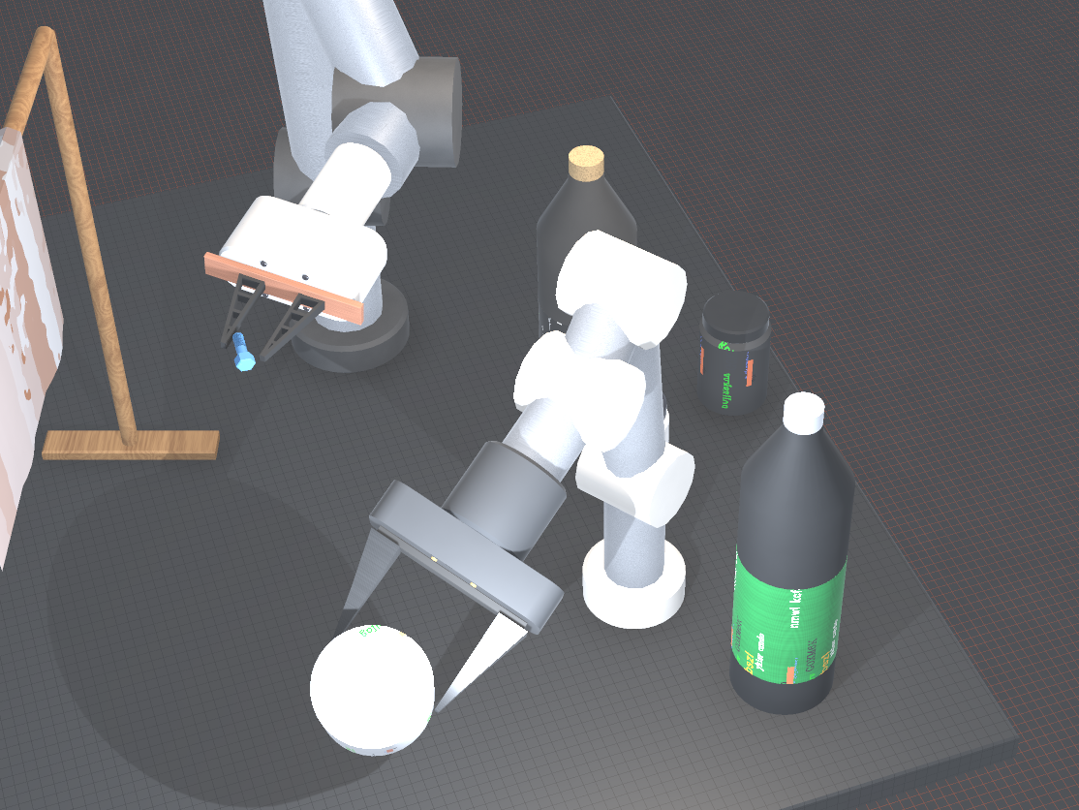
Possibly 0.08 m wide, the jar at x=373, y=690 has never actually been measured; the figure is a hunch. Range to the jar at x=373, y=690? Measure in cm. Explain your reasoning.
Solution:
Actual size ≈ 8.5 cm
Edge pixels: (310, 690), (433, 690)
Size in the image = 433 - 310 = 123 px
Focal length ≈ 2170 px
Distance = focal length × actual size / size in the image = 2170 × 8.5 / 123 = 150.0 cm
